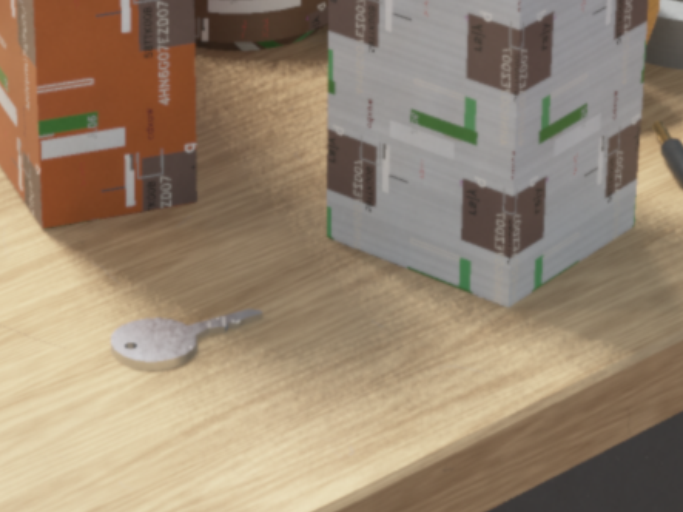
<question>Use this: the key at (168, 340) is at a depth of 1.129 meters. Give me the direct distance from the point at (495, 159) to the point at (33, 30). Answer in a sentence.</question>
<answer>A string stretched from the point at (495, 159) to the point at (33, 30) would measure 0.175 meters.</answer>
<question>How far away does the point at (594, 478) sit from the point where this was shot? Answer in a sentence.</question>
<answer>The camera sees the point at (594, 478) at a depth of 2.142 meters.</answer>
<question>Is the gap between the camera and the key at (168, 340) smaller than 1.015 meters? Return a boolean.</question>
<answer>false</answer>
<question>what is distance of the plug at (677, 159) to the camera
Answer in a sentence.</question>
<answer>The plug at (677, 159) has a depth from the camera of 1.243 meters.</answer>
